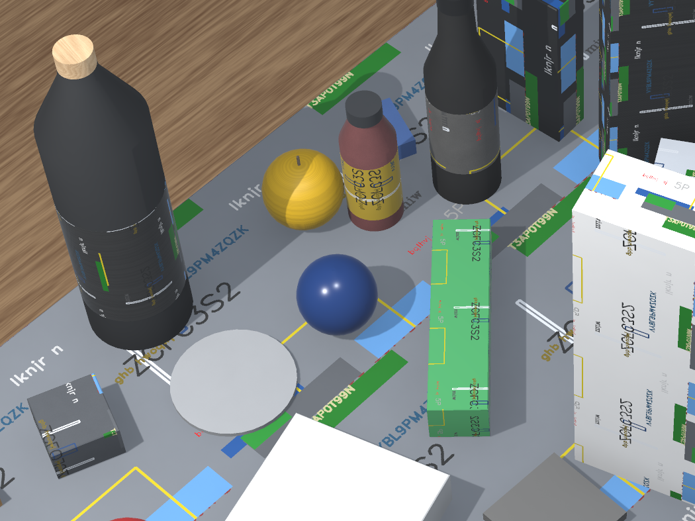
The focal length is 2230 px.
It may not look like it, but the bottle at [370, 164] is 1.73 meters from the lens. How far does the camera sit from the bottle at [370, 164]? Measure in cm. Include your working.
Depth = 173.0 cm (given)
Answer: 173.0 cm
